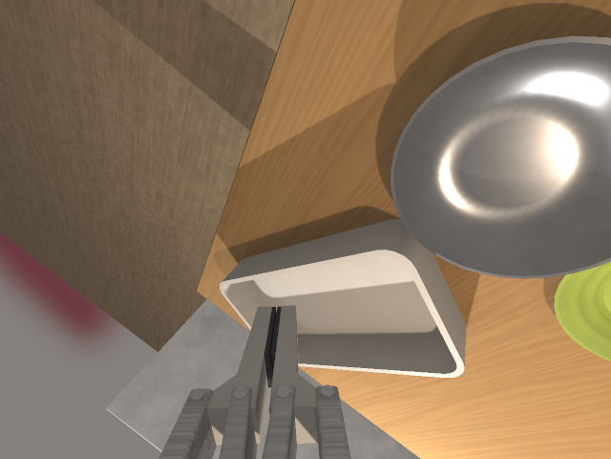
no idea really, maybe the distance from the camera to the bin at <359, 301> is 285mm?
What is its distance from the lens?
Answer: It's 424mm away.
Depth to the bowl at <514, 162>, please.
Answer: I'd estimate 246mm.
